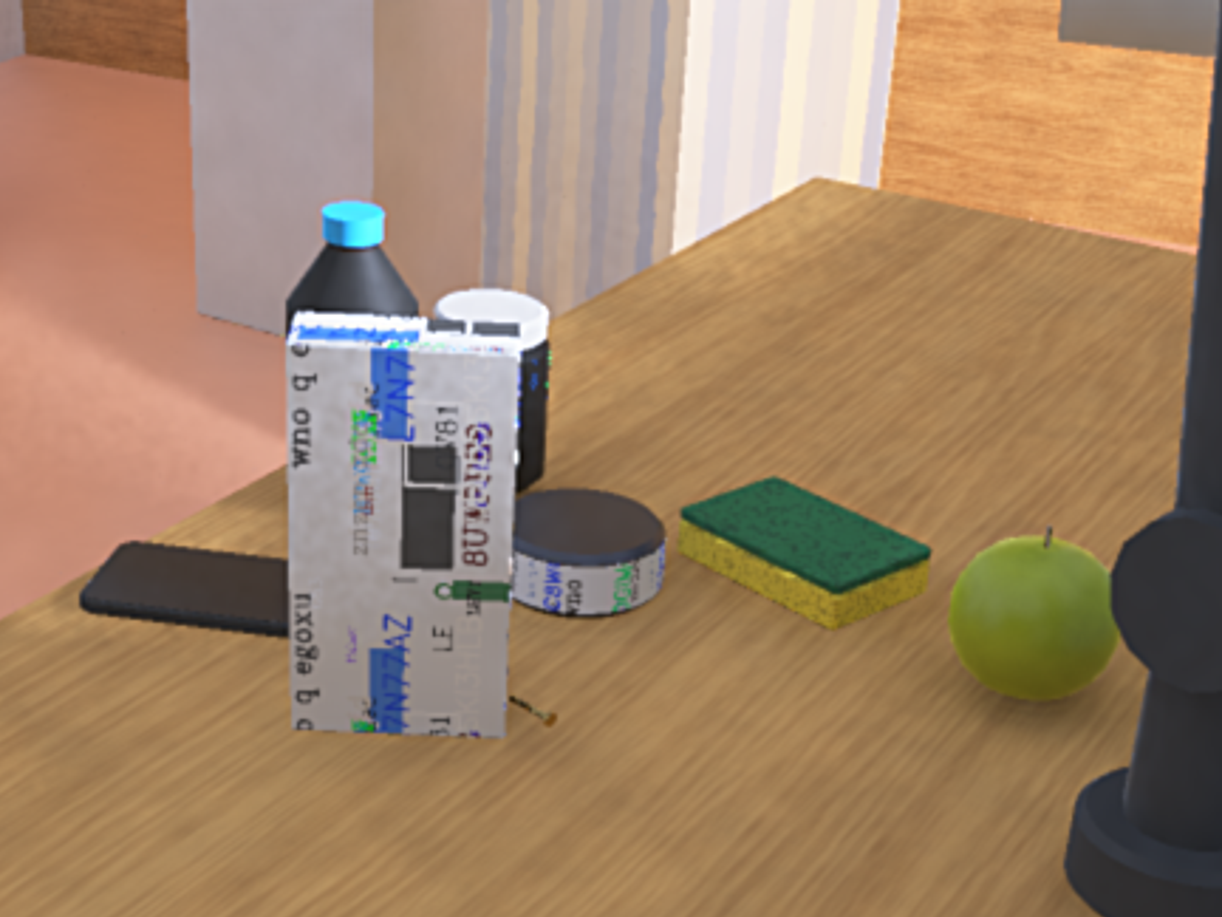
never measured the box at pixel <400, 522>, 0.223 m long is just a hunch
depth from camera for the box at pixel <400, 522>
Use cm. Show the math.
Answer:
Actual size ≈ 18.3 cm
Endpoints: (388, 731), (404, 318)
Size in the image = √((404 − 388)² + (731 − 318)²) = 413 px
Focal length ≈ 2250 px
Distance from the camera = focal length × actual size / size in the image = 2250 × 18.3 / 413 = 99.7 cm
